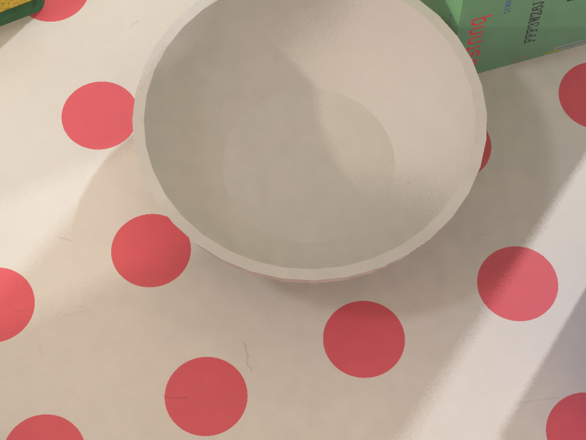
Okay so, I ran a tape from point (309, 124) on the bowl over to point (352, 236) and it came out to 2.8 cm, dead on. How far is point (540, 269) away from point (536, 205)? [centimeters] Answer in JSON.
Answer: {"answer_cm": 1.5}
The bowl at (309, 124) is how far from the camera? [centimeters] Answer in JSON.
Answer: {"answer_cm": 36.8}
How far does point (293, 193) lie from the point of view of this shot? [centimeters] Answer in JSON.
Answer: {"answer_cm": 36.2}
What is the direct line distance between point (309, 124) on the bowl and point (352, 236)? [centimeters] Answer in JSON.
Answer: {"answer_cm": 2.8}
